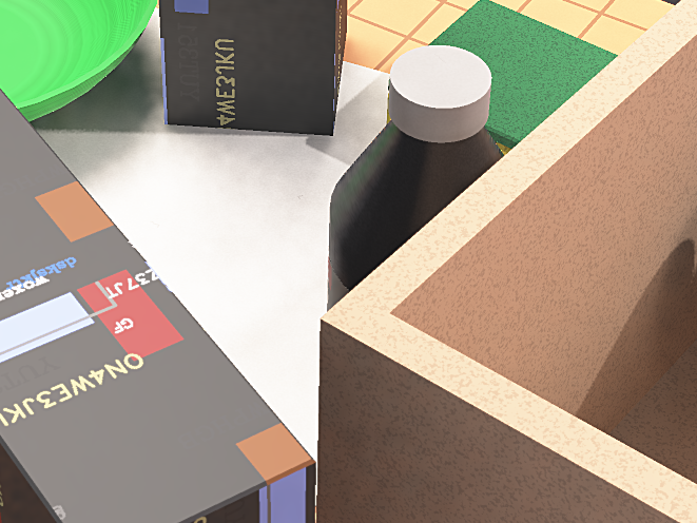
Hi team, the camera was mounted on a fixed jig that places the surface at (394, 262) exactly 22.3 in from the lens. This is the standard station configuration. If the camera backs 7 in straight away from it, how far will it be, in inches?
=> 29.3 in
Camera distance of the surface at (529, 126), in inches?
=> 32.5 in
